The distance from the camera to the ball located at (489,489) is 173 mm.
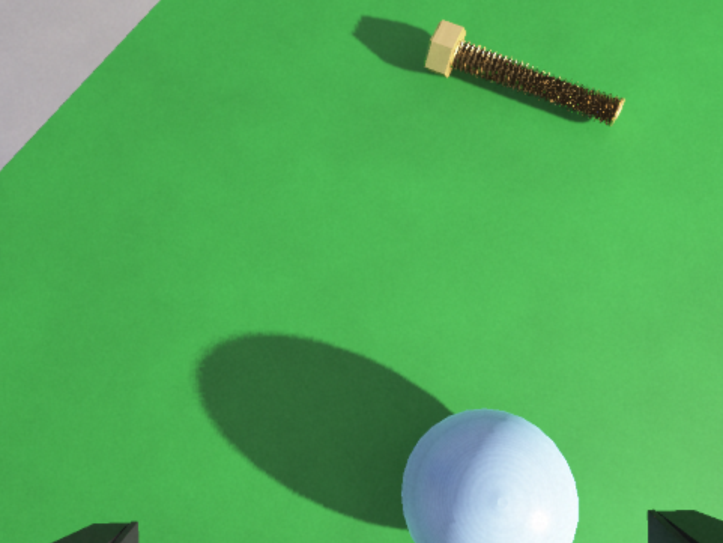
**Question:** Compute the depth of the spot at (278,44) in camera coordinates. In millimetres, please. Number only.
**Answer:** 287

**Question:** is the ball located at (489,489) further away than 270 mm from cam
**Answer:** No.

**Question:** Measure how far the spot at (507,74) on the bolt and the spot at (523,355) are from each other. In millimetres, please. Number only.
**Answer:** 121

